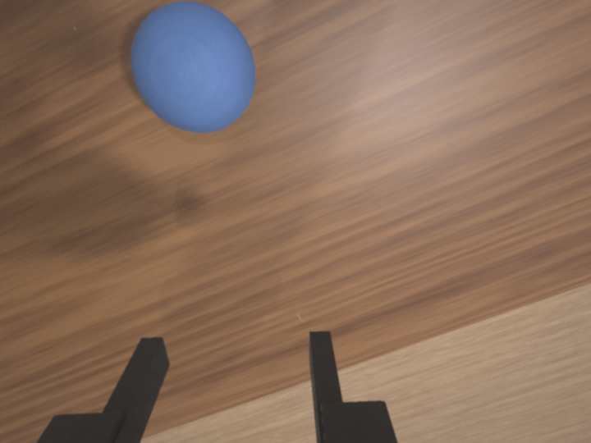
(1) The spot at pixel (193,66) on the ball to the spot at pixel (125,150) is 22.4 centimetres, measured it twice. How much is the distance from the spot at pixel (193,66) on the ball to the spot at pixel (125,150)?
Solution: 22.4 centimetres
